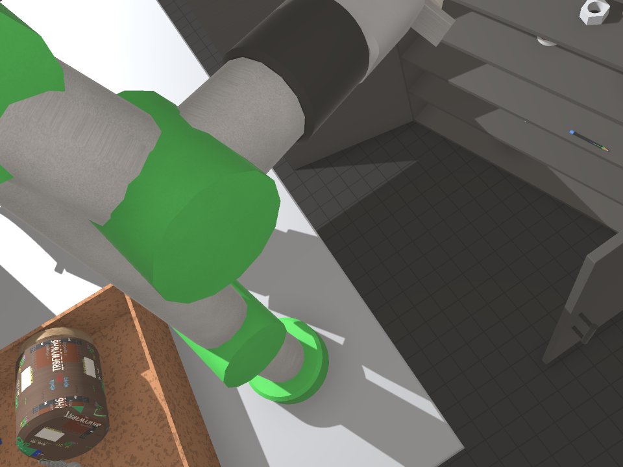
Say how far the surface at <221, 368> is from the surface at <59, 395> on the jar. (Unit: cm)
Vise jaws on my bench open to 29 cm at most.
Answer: 23.8 cm
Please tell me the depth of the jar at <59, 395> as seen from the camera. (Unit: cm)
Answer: 58 cm
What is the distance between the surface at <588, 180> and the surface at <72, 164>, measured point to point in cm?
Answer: 130.9 cm
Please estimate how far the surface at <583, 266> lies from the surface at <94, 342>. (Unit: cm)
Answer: 62.5 cm
